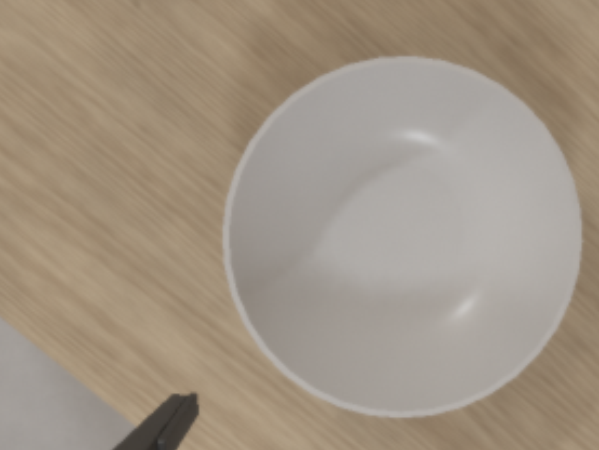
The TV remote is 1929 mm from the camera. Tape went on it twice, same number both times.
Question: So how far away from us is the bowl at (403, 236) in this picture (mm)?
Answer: 402

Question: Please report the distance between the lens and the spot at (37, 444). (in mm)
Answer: 1092

